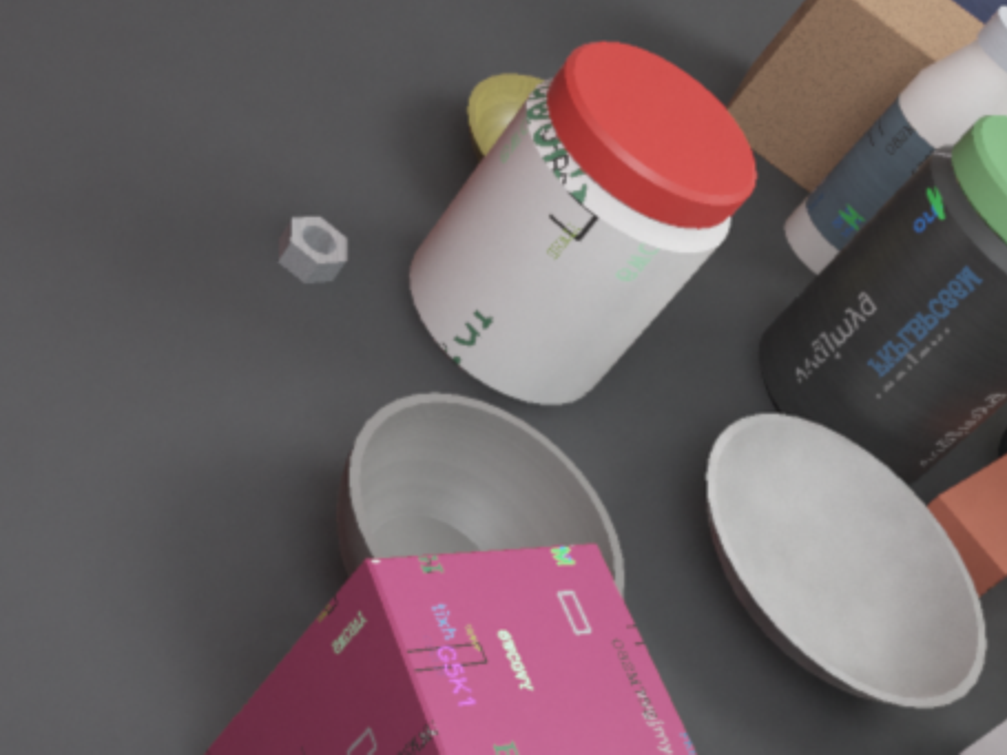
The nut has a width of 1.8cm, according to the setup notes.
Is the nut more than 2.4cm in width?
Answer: no
